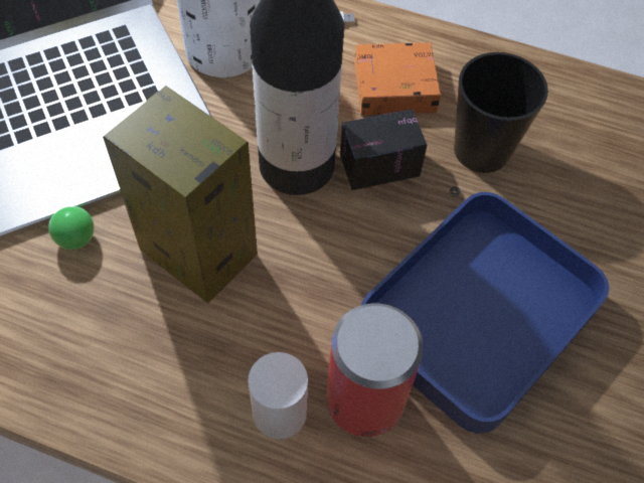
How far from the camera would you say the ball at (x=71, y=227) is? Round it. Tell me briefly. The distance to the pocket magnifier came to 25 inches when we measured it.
The distance between the lens and the ball at (x=71, y=227) is 28 inches.
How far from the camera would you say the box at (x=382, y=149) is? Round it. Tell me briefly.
The box at (x=382, y=149) is at a depth of 29 inches.
